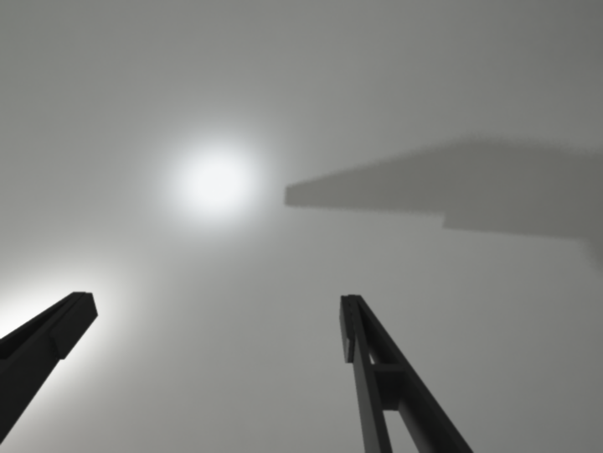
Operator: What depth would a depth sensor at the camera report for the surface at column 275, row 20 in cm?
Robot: 12.8 centimeters.
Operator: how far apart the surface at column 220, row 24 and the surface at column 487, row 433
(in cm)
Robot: 18.5 centimeters.
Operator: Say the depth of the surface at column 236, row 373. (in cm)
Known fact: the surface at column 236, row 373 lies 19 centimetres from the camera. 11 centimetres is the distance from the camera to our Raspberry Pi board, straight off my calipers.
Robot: 19 centimeters.
